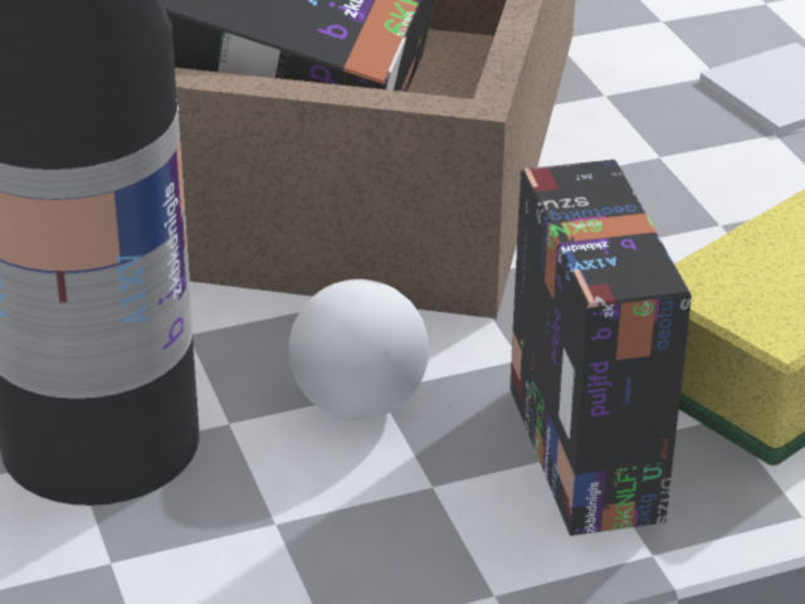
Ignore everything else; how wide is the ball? 1.6 in
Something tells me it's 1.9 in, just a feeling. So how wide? 1.6 in
